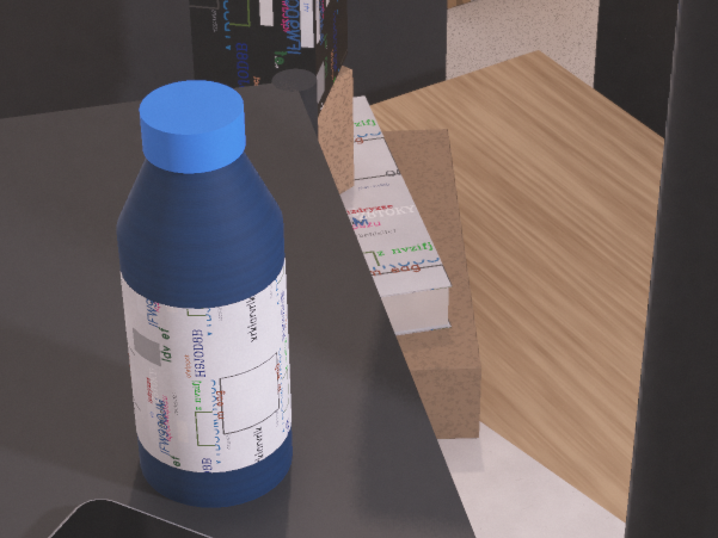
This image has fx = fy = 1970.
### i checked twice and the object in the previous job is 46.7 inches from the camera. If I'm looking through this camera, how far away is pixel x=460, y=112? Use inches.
About 53.9 inches.

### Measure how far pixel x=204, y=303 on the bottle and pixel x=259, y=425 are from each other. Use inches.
About 2.1 inches apart.

